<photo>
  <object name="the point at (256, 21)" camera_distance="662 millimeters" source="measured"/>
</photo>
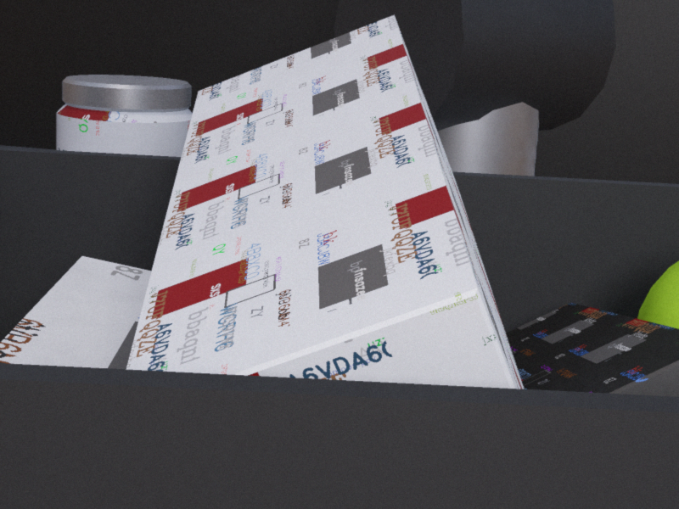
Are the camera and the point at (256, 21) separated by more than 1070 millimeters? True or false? false
